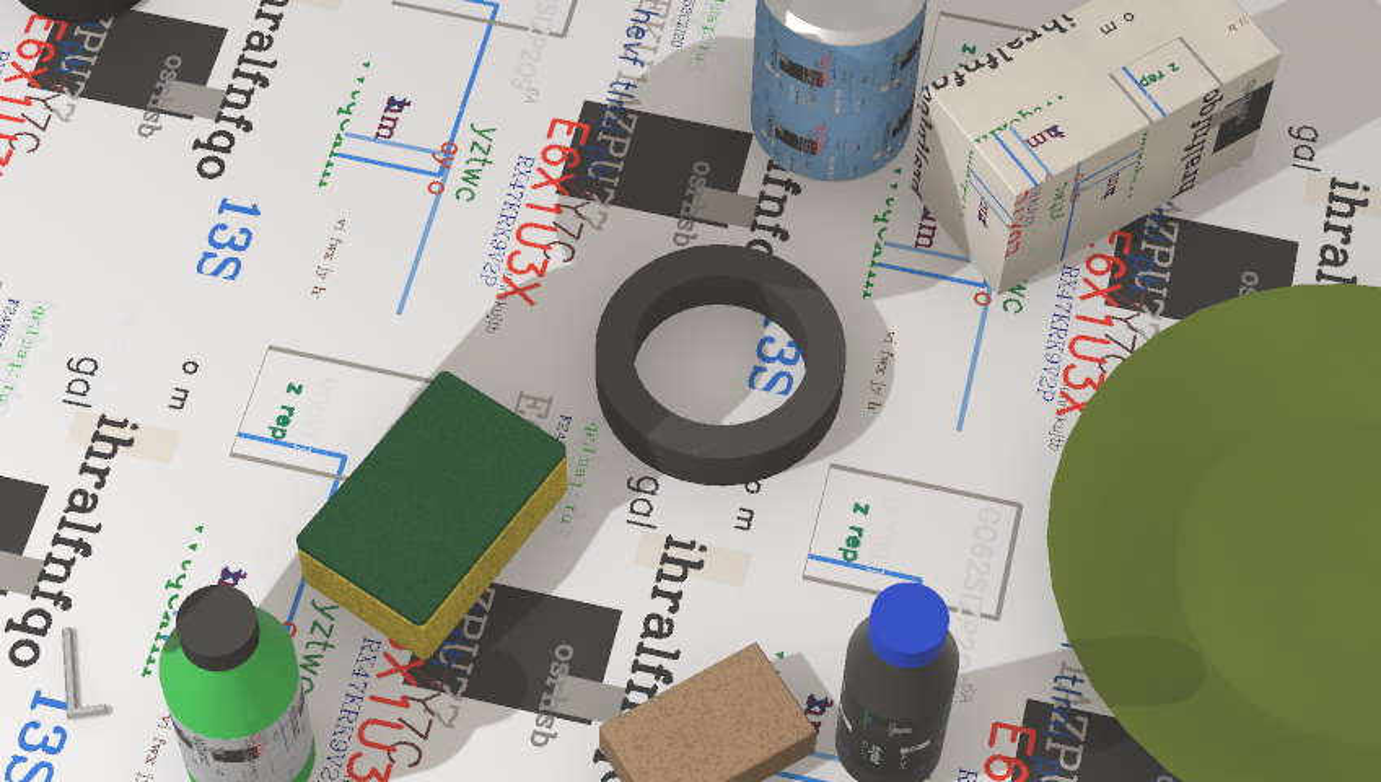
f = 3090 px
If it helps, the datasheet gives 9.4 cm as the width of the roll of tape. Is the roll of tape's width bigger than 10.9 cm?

No

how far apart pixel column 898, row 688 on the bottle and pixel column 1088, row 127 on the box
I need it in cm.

25.2

